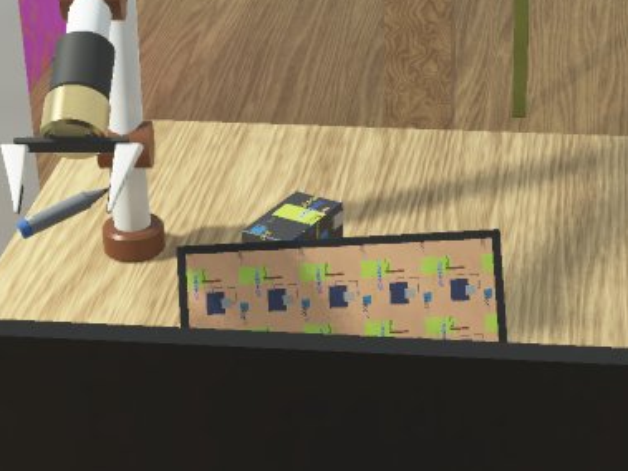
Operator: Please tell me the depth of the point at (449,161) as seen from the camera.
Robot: Maybe 2.464 m.
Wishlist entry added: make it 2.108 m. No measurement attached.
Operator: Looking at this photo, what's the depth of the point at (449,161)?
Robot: Close to 2.464 m.
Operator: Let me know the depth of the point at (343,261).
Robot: About 1.902 m from the camera.
